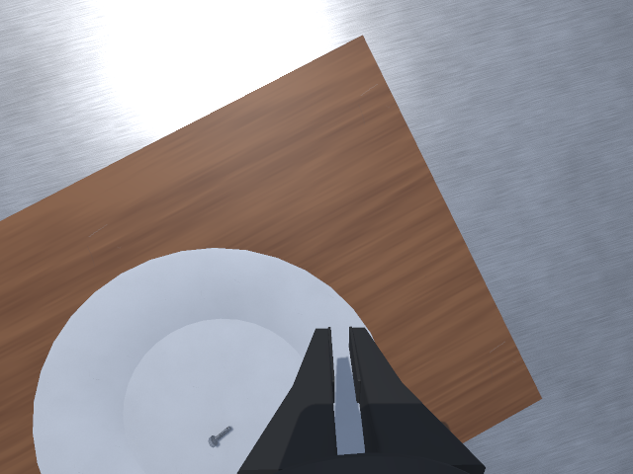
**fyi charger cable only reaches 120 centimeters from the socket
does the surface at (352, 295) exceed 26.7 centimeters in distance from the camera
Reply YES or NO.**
NO.

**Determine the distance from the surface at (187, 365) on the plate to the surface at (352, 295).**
12.7 centimeters.

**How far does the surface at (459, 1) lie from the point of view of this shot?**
22.3 centimeters.

